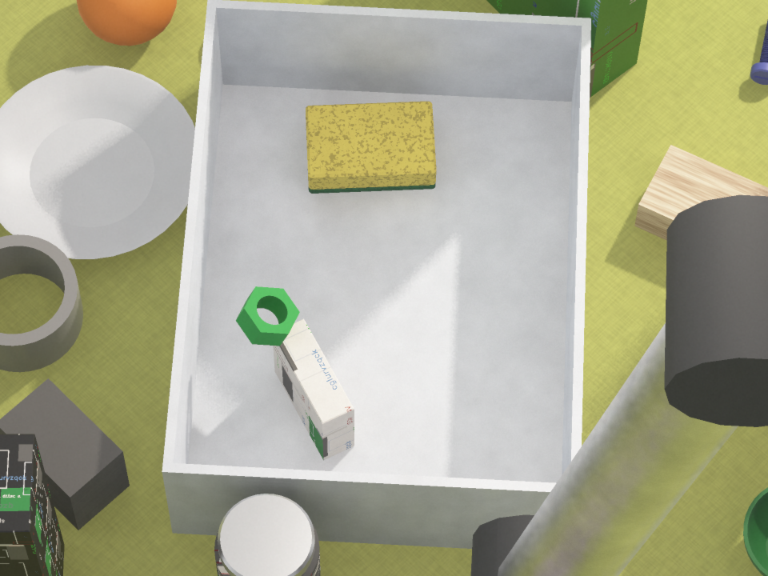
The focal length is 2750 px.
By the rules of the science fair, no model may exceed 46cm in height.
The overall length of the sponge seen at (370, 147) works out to 10cm.
